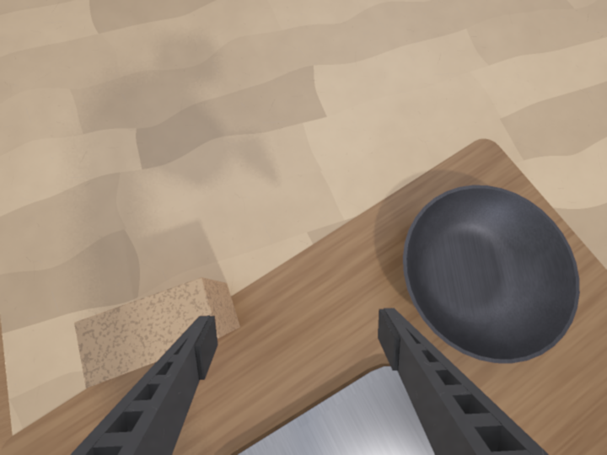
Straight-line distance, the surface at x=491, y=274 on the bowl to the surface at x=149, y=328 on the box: 28.7 cm.
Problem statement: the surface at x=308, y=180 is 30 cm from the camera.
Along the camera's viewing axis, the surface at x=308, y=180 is 30 cm out.
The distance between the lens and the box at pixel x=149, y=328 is 19 cm.
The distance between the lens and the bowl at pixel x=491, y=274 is 27.7 cm.
